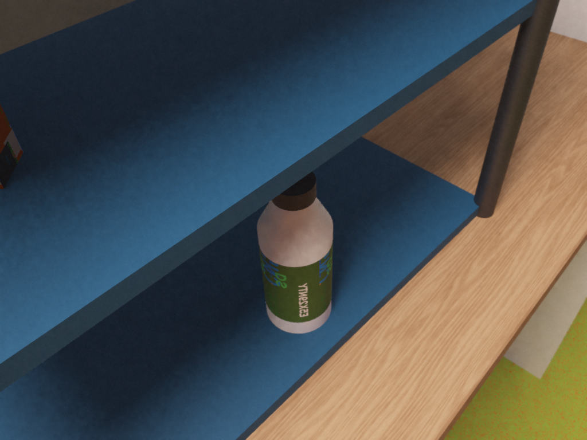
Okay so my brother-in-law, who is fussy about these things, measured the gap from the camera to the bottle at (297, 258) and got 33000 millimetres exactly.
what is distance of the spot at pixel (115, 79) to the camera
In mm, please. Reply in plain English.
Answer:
Somewhere near 326 millimetres.
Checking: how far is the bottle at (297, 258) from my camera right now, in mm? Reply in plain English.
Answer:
Roughly 370 millimetres. The 33000 millimetres figure must have the wrong number or unit.
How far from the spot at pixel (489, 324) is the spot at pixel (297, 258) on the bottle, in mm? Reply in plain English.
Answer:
It's about 185 millimetres.
